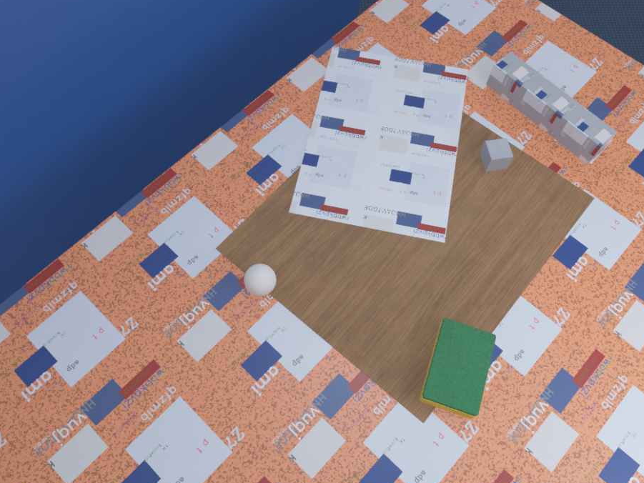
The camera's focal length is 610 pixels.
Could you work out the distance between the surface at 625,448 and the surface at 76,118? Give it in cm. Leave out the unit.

85.8

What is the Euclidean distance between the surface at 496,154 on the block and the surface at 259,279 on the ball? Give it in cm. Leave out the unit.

36.2

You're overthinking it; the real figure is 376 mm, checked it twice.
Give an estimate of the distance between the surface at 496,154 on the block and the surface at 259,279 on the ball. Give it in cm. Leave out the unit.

37.6

